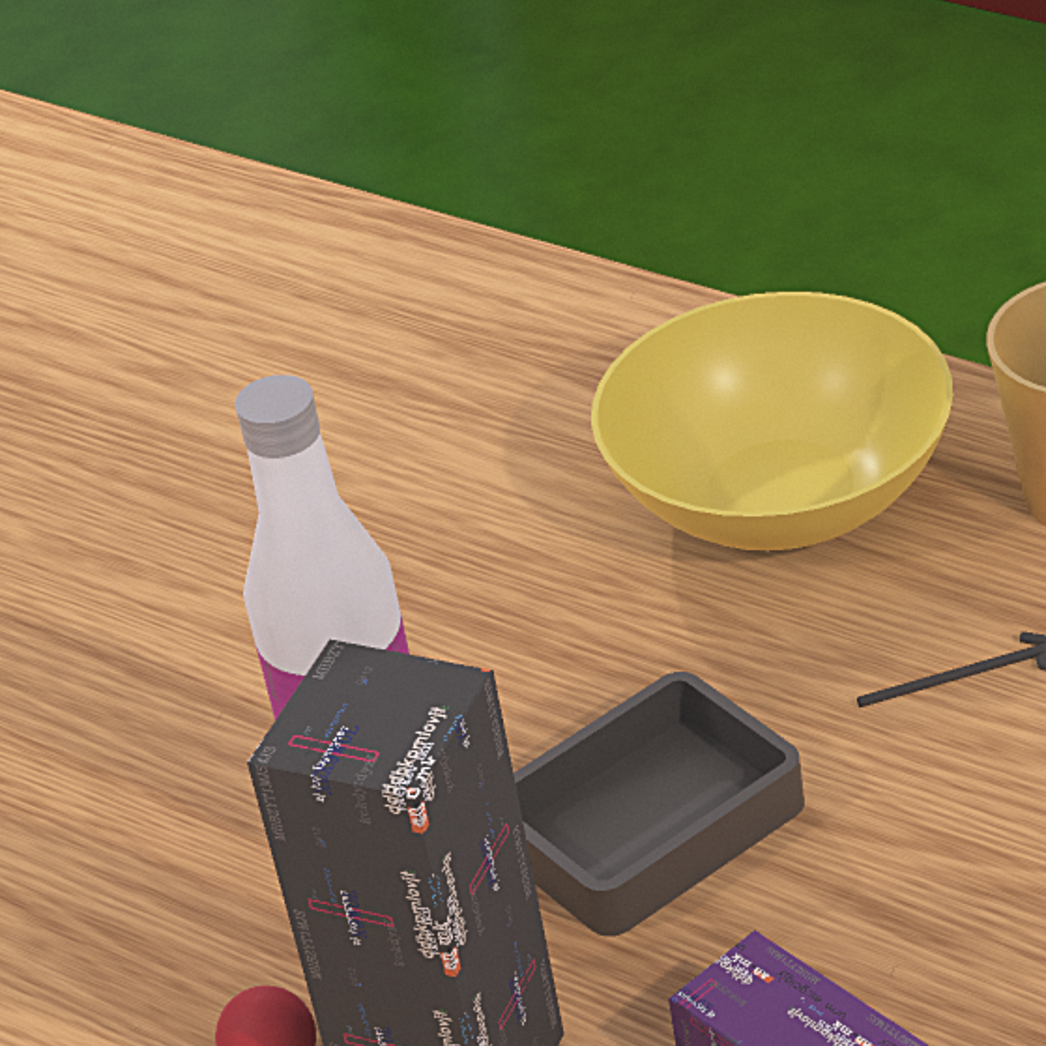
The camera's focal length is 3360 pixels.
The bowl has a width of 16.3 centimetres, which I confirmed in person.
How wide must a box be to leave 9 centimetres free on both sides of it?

34.3 centimetres

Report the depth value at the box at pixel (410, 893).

~120.1 centimetres

